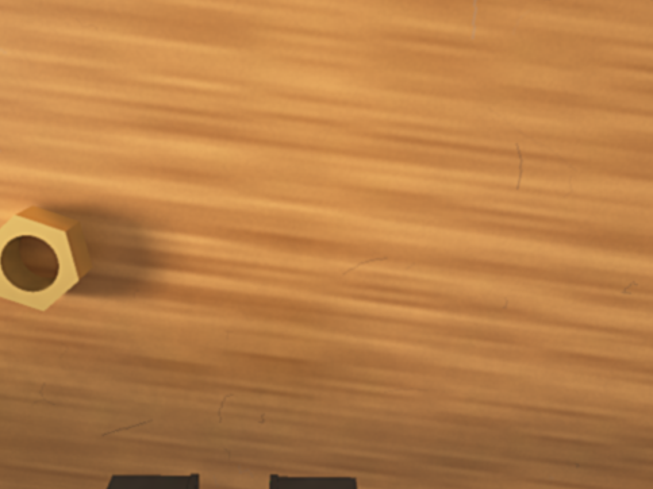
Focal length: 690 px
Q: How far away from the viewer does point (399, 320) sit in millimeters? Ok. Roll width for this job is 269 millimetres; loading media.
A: 136 millimetres
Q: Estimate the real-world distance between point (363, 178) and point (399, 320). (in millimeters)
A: 29 millimetres
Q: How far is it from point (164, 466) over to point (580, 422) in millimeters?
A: 86 millimetres
